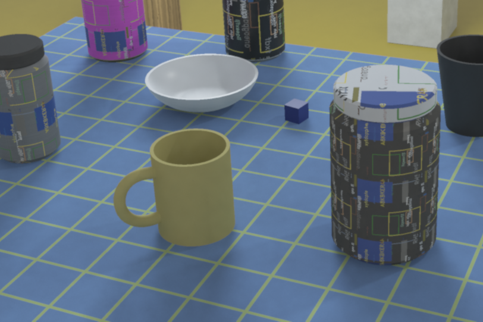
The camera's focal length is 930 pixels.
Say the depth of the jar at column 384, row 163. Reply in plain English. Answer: Maybe 27.4in.
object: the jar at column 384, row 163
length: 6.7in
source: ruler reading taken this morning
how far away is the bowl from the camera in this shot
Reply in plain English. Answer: 45.4in from the camera.
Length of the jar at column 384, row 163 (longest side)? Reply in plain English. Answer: According to the information above, 6.7in.
